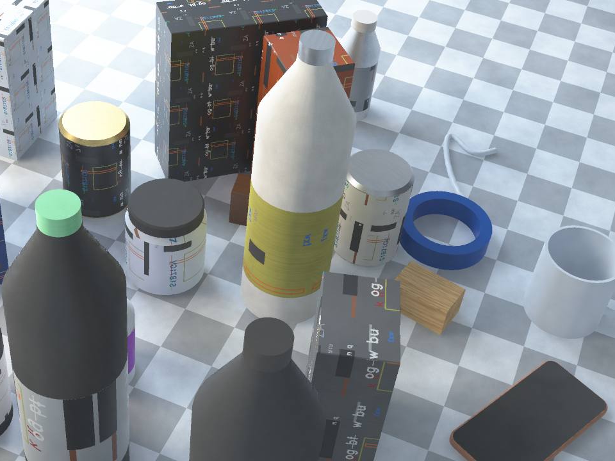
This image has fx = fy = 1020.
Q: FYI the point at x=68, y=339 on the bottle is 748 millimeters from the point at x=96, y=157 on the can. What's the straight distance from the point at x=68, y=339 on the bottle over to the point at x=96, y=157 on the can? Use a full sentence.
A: Taking depth into account, the point at x=68, y=339 on the bottle and the point at x=96, y=157 on the can are 748 millimeters apart.
